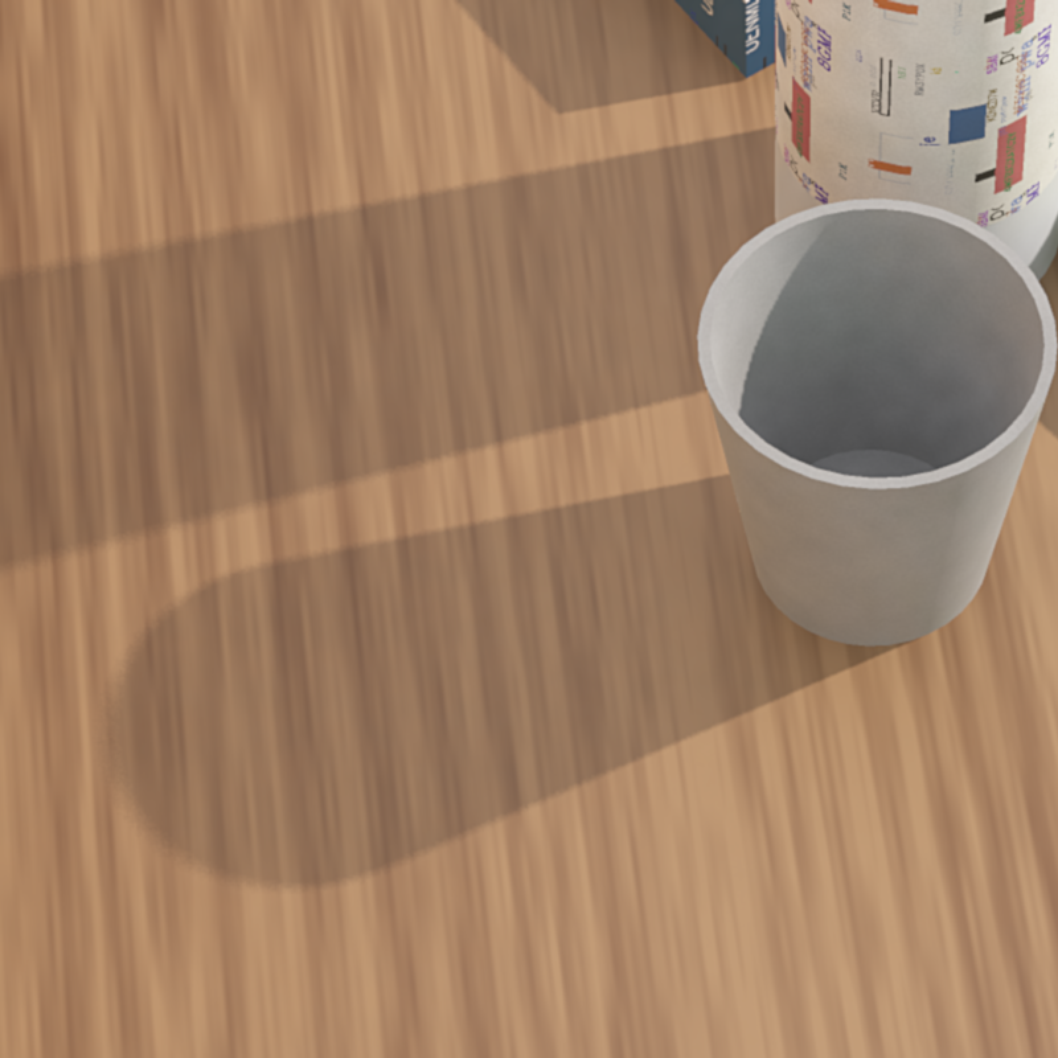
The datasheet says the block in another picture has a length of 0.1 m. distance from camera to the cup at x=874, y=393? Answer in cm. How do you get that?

Actual span ≈ 8.1 cm
Edge pixels: (700, 360), (1020, 470)
Apparent span = sqrt((1020 - 700)^2 + (470 - 360)^2) = 338 px
Focal length ≈ 5120 px
Distance = focal length * actual span / apparent span = 5120 * 8.1 / 338 = 122.7 cm
